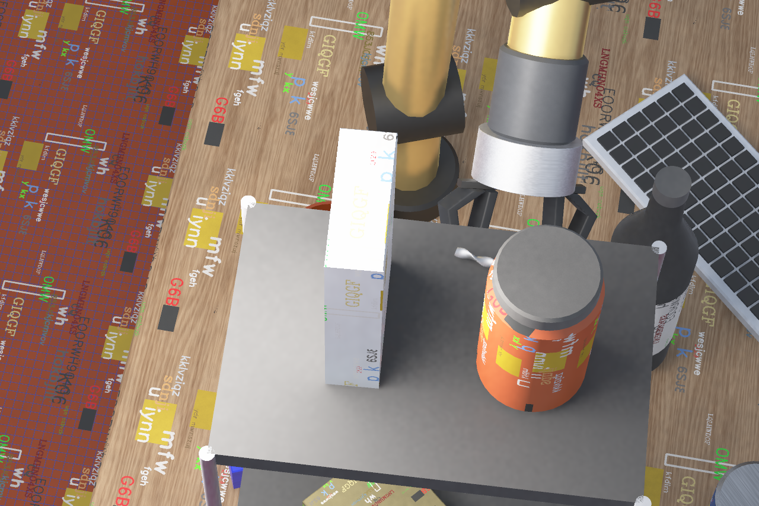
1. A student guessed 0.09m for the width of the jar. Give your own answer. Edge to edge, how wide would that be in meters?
roughly 0.07m
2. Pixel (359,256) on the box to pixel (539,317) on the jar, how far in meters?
roughly 0.12m
